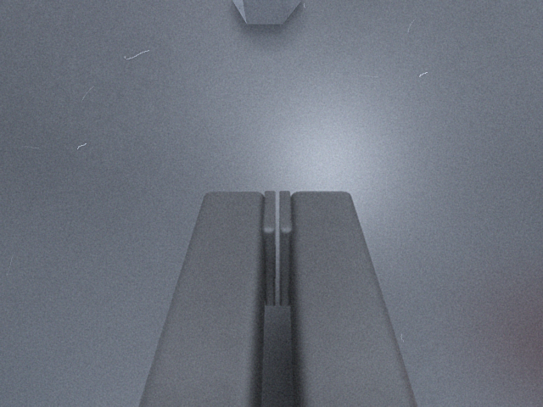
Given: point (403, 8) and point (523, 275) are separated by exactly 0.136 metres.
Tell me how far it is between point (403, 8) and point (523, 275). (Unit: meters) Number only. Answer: 0.136
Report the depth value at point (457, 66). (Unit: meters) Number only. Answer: 0.164
